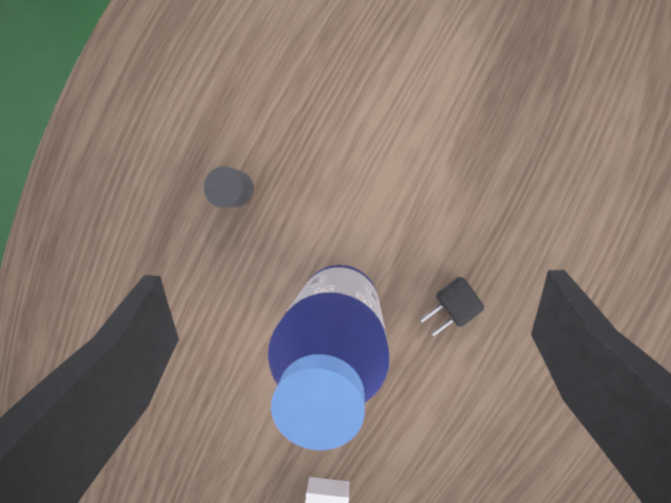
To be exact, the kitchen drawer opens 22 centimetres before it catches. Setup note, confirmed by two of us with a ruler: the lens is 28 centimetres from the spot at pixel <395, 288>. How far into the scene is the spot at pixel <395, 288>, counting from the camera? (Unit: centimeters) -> 28 centimetres.
